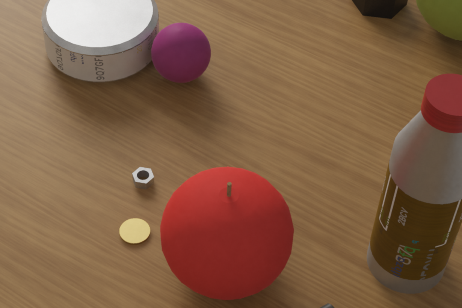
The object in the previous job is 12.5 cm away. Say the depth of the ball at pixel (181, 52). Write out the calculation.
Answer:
Actual span ≈ 4.2 cm
Edge pixels: (151, 52), (210, 52)
Span in the image = 210 - 151 = 59 px
Focal length ≈ 990 px
Depth = focal length · actual span / span in the image = 990 · 4.2 / 59 = 70.5 cm
